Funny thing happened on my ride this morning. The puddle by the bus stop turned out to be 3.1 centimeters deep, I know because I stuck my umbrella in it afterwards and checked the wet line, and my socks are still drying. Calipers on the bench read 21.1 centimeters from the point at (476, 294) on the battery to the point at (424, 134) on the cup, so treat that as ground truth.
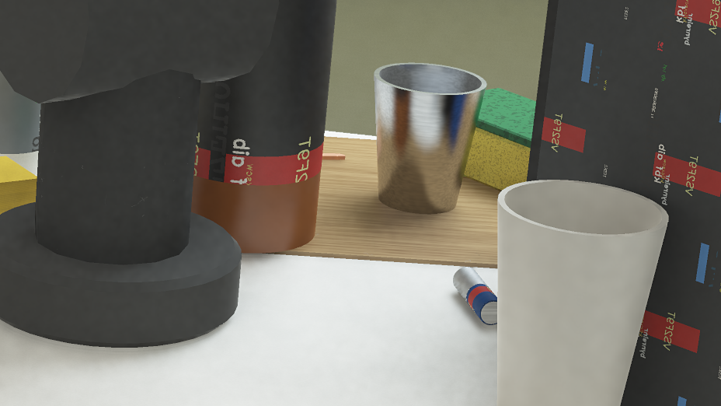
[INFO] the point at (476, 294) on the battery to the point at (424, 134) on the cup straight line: 21.1 centimeters
